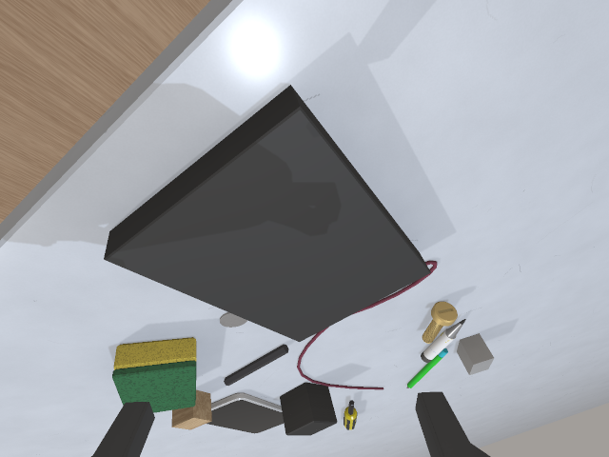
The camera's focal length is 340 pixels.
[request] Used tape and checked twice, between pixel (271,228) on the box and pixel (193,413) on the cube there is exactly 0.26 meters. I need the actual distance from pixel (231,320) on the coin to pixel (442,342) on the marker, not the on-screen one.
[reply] 0.252 meters
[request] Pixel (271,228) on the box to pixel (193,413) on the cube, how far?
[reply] 0.26 meters
